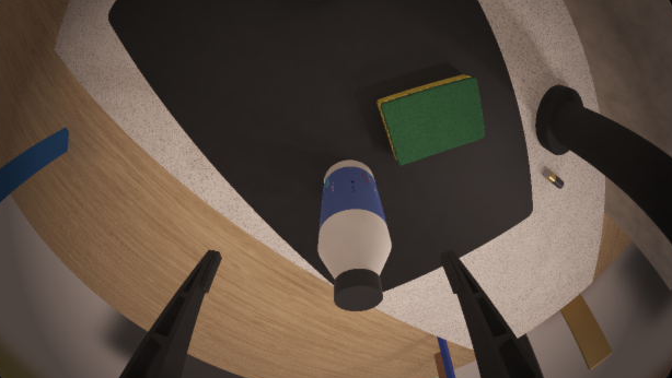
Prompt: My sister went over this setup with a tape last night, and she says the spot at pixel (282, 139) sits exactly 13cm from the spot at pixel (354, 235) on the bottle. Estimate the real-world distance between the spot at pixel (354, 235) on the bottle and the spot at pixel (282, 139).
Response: Straight line: 13cm.

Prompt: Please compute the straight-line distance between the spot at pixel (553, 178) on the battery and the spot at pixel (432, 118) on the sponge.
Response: I get 22.7cm.

